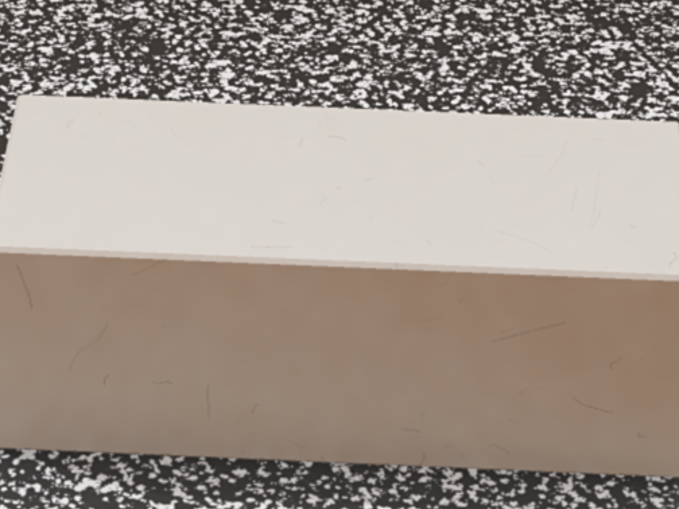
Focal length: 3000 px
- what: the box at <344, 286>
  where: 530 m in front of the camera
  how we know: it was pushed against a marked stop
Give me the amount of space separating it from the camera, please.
530 m can't be right. It looks like about 531 millimetres.
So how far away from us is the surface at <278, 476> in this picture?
548 millimetres
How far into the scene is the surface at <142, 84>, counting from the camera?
670 millimetres
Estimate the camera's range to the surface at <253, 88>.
670 millimetres
